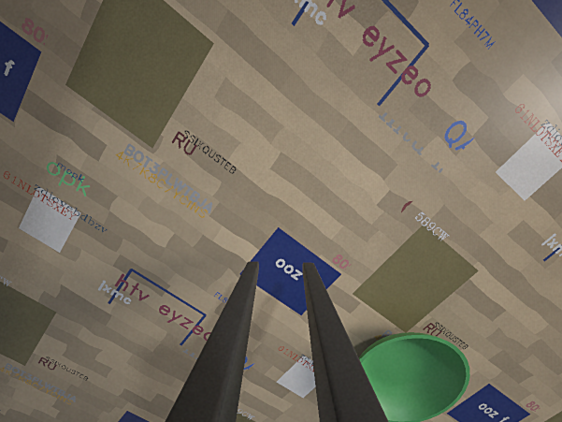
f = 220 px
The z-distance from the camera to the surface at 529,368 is 18.7 cm.
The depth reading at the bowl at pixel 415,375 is 18.7 cm.
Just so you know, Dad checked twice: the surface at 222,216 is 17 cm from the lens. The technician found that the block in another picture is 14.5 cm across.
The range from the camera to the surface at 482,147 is 15.3 cm.
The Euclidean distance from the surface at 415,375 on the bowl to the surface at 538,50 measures 26.5 cm.
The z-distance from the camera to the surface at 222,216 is 17 cm.
